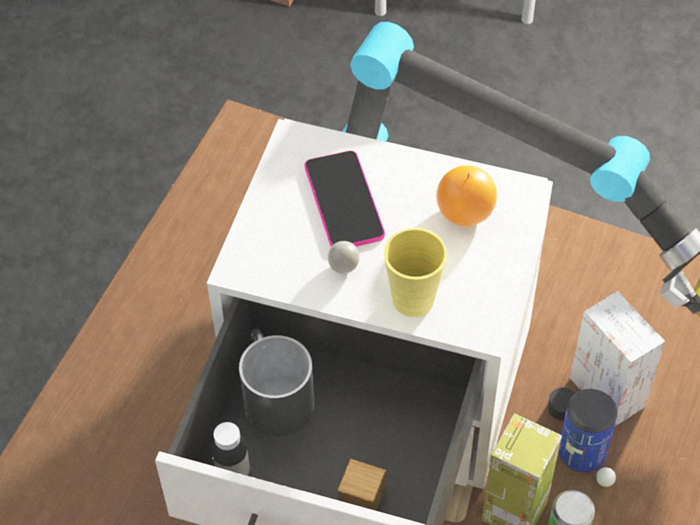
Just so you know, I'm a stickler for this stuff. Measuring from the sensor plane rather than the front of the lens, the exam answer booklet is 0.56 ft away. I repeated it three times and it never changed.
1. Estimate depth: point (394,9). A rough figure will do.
13 ft
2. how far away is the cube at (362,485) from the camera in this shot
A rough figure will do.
6 ft
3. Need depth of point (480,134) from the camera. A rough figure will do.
12 ft
